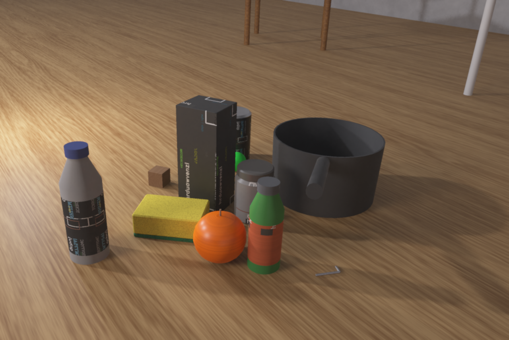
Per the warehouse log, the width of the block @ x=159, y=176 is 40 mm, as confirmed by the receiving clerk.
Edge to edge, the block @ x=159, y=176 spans 40 mm.
